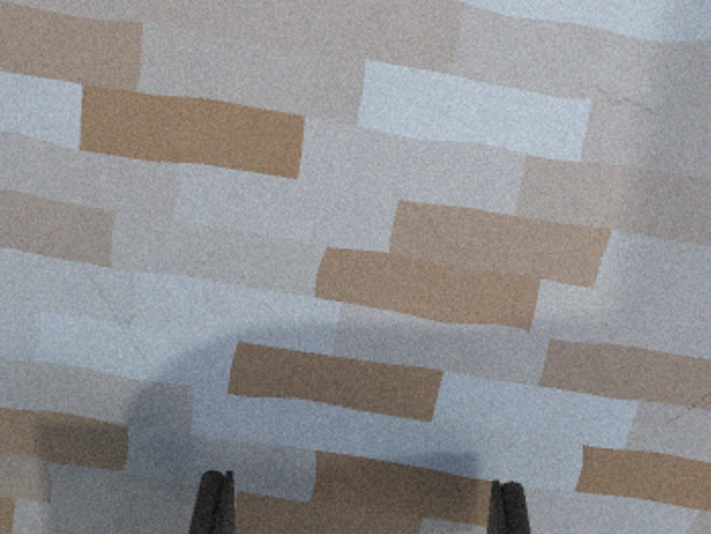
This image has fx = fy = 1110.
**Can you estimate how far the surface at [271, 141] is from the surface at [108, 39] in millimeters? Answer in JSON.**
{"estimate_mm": 24}

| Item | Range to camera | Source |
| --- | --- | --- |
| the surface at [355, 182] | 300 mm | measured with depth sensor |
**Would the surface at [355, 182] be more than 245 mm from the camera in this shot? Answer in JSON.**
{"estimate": true}

